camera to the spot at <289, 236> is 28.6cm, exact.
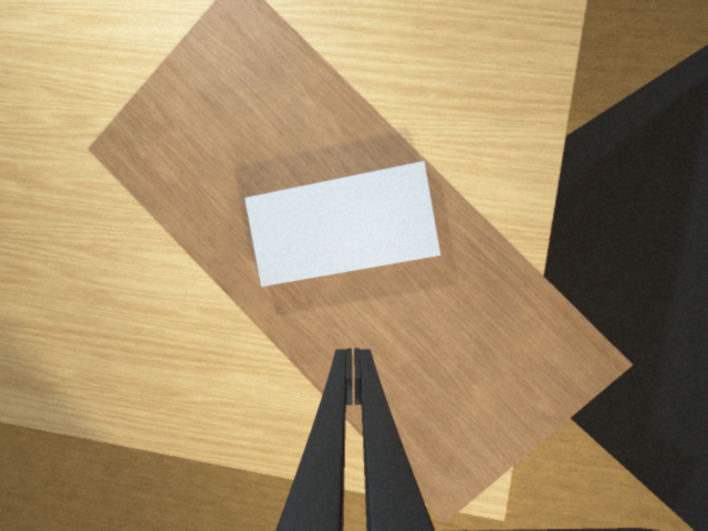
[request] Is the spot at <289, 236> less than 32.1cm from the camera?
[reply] Yes.
